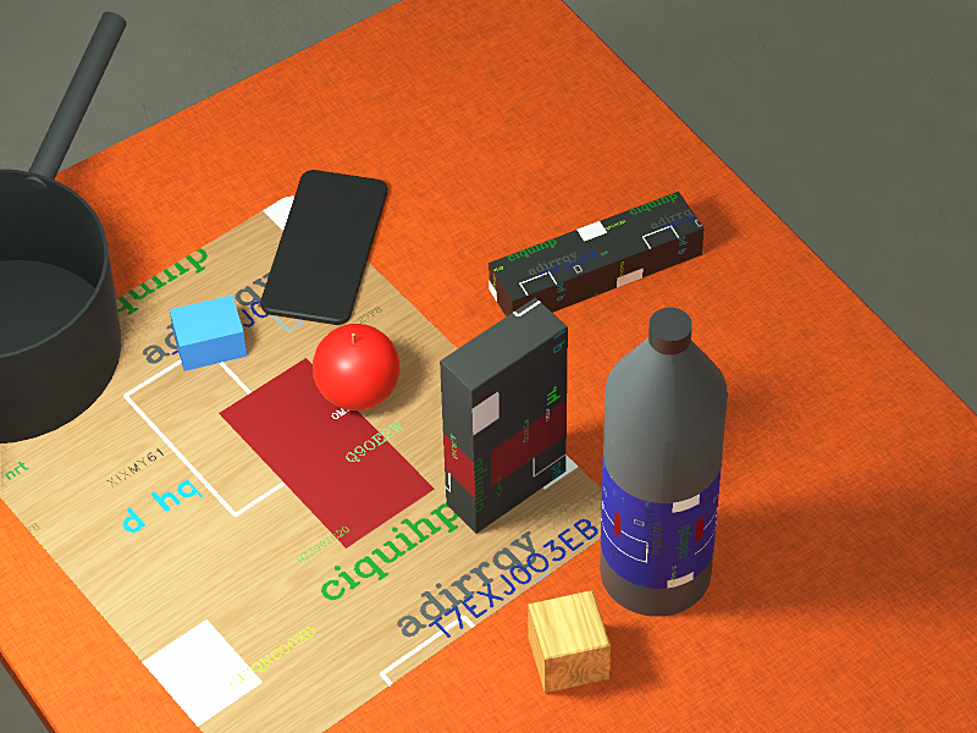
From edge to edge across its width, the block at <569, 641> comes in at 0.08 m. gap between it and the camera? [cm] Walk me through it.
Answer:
Physical span ~ 8.0 cm (as stated)
Edge pixels: (531, 649), (606, 633)
Span in the image = sqrt((606 - 531)**2 + (649 - 633)**2) = 77 px
Focal length ~ 2800 px
Depth = focal length * physical span / span in the image = 2800 * 8.0 / 77 = 290.9 cm
